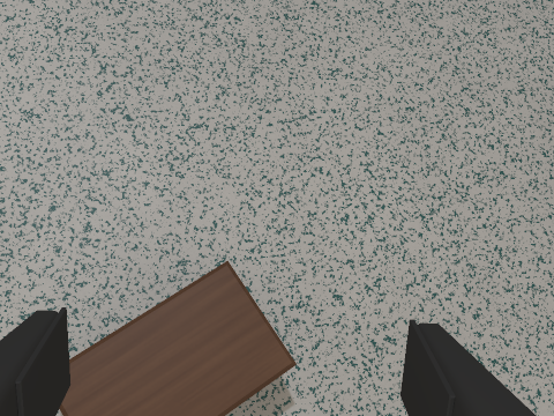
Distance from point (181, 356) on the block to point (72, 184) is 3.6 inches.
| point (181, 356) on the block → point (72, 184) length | 3.6 inches |
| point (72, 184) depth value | 10.2 inches |
